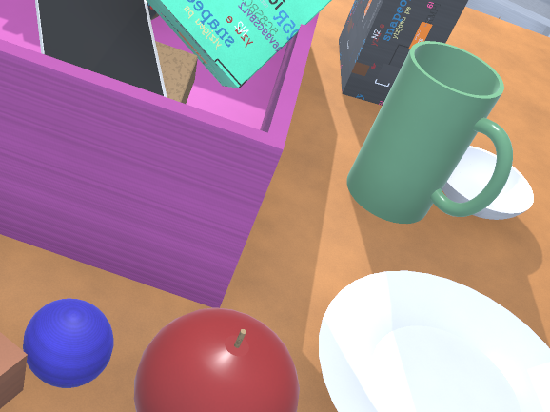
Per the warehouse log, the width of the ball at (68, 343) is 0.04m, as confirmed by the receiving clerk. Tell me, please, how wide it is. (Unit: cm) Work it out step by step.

Physical size = 4.0 cm (given)
Answer: 4.0 cm
